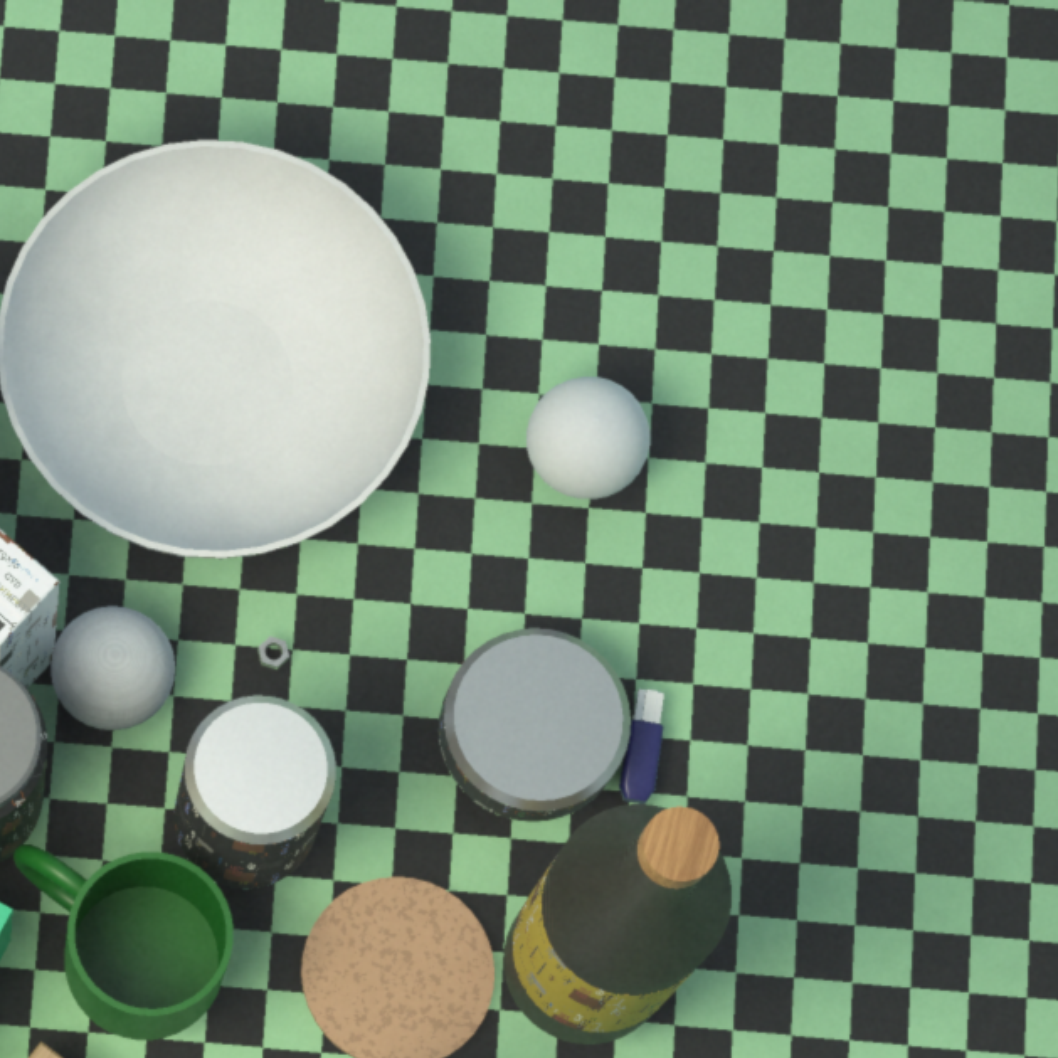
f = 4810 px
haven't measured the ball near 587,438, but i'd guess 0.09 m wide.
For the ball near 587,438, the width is 0.06 m.
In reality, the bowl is 0.2 m wide.
